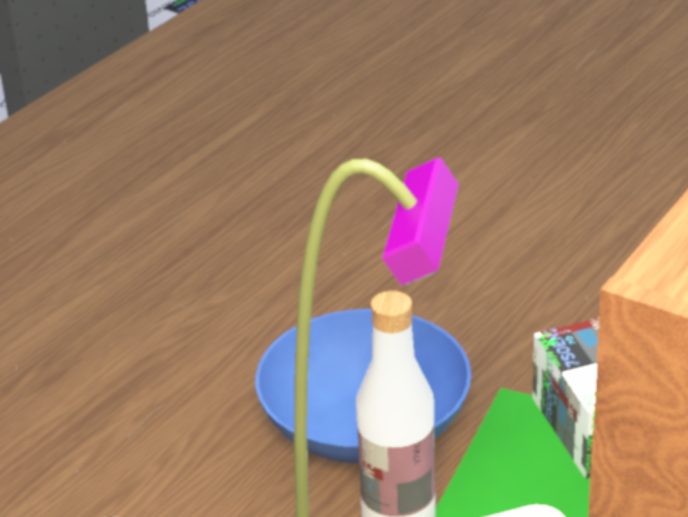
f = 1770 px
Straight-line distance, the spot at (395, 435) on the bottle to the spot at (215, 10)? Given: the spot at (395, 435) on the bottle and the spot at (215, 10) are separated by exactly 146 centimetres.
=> 146 centimetres.
